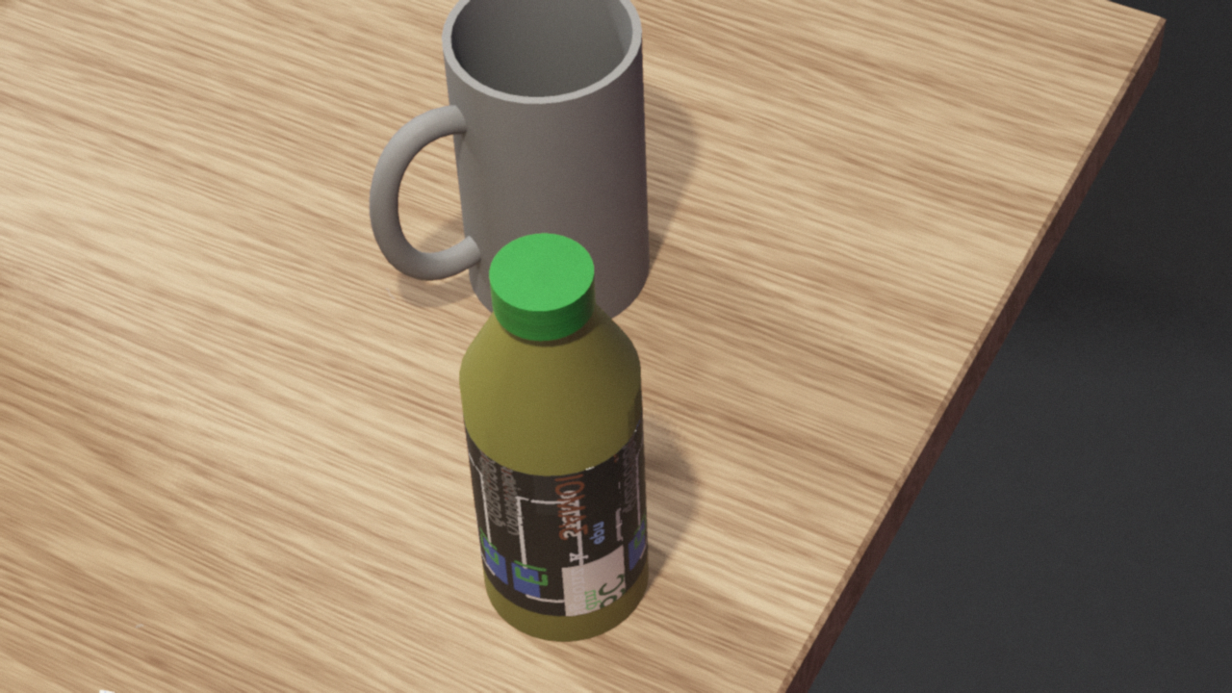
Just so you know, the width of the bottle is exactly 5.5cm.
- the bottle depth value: 73.9cm
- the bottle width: 5.5cm
